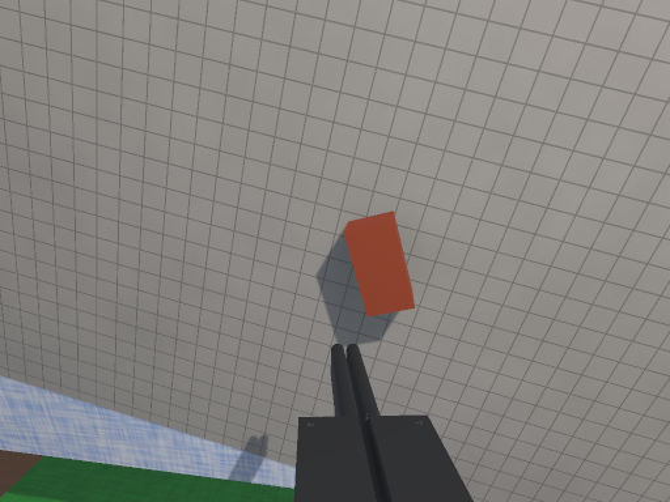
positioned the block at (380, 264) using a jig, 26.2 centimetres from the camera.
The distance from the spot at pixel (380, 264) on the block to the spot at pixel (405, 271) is 1.8 centimetres.
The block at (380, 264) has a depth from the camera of 26.2 centimetres.
